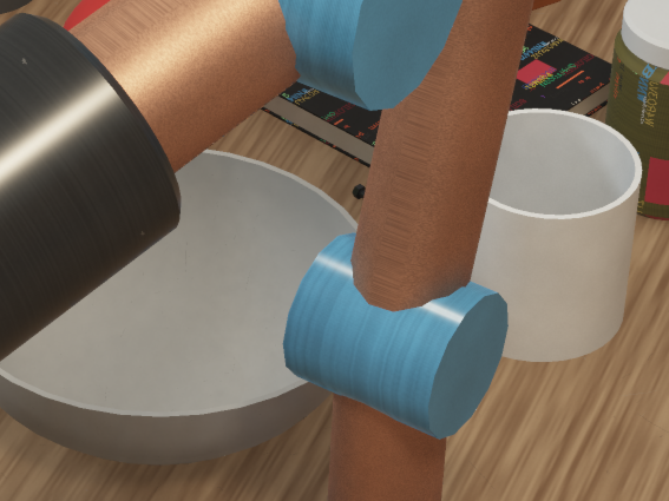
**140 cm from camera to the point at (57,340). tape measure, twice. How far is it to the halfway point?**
70 cm

